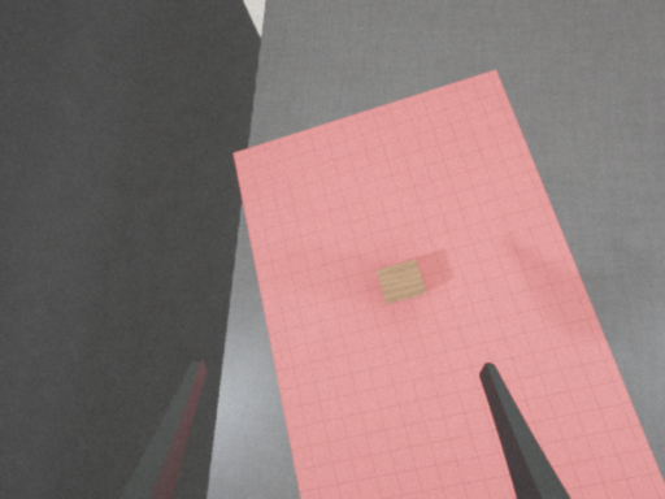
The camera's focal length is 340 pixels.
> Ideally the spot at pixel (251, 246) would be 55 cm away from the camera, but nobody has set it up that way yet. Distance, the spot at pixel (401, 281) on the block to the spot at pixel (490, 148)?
19.7 cm.
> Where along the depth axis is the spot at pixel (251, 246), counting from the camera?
41.8 cm.
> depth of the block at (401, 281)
32.9 cm.
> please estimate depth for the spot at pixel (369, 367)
37 cm.
